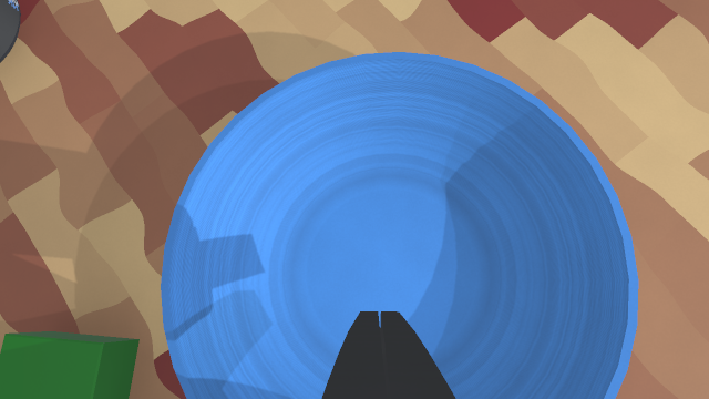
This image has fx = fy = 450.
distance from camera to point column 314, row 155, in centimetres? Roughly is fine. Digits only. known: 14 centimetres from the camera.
14

